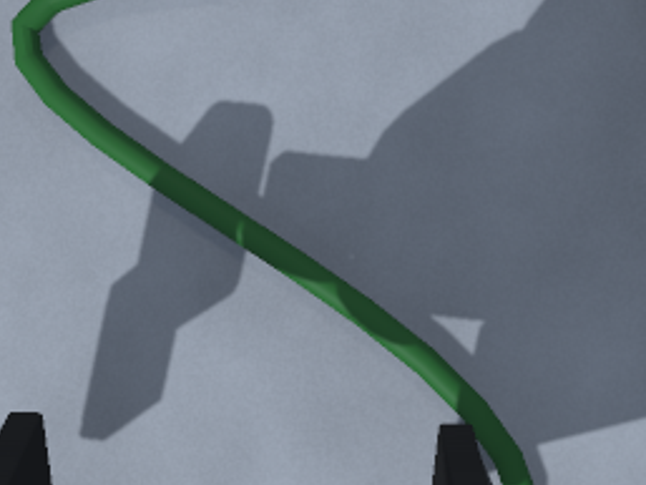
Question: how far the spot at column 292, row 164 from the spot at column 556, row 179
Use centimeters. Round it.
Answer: 5 cm

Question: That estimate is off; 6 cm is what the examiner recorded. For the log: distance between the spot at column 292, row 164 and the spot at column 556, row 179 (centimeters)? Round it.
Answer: 6 cm

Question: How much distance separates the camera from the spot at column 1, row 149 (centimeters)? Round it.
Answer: 19 cm

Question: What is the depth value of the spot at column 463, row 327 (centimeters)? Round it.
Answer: 18 cm

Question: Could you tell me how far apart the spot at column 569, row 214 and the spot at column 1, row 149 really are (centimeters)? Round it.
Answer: 13 cm

